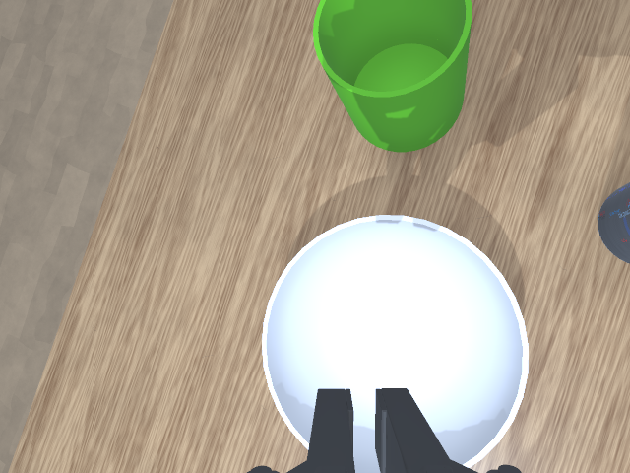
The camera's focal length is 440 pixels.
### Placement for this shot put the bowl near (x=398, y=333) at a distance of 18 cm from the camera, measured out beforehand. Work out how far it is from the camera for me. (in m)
0.18 m.

